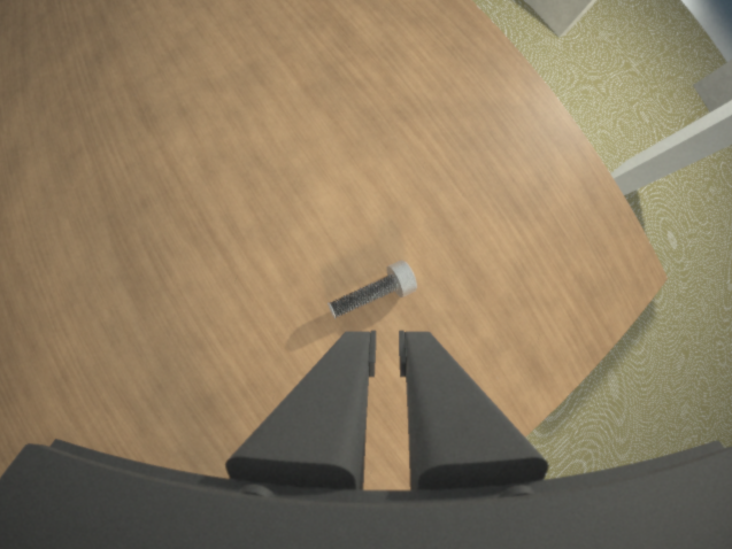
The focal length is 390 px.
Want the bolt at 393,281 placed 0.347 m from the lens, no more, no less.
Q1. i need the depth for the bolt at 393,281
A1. 0.421 m or so.

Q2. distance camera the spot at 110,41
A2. Roughly 0.437 m.

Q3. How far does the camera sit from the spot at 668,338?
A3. About 1.59 m from the camera.

